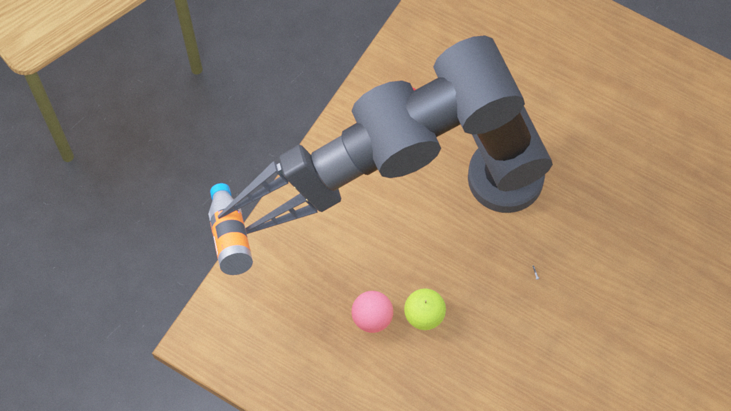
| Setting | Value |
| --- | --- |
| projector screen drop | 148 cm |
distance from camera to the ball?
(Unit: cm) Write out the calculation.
True size ≈ 6.5 cm
Edge pixels: (357, 326), (387, 297)
Size in pixels = √((387 - 357)² + (326 - 297)²) = 42 px
Focal length ≈ 1460 px
Distance from the camera = focal length · true size / size in pixels = 1460 · 6.5 / 42 = 226.0 cm
